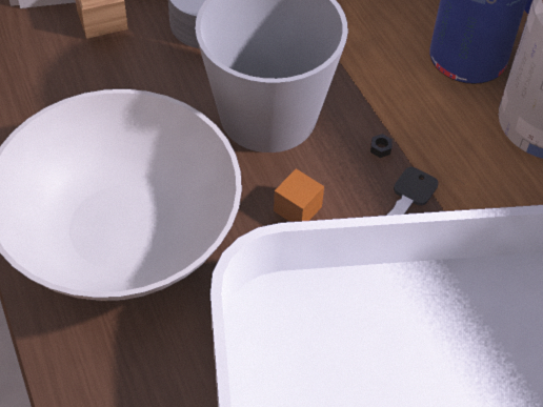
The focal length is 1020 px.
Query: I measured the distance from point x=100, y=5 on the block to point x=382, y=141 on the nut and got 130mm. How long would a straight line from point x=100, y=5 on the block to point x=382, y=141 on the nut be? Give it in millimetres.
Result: 130
